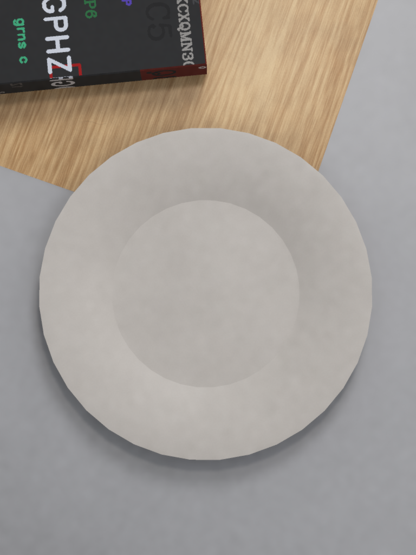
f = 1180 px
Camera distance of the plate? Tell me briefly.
About 74.9 centimetres.

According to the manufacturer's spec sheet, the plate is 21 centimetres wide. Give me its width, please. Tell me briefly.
From what you told me, 21 centimetres.

